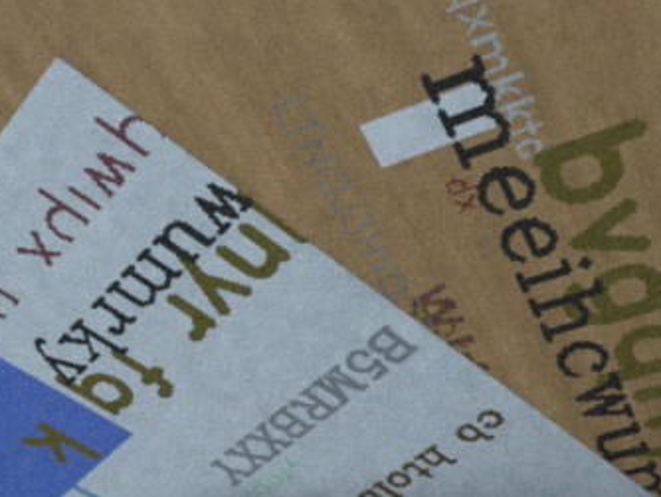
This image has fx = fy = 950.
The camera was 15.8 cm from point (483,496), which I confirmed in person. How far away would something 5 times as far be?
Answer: 79 cm
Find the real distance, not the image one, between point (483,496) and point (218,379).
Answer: about 4.9 cm
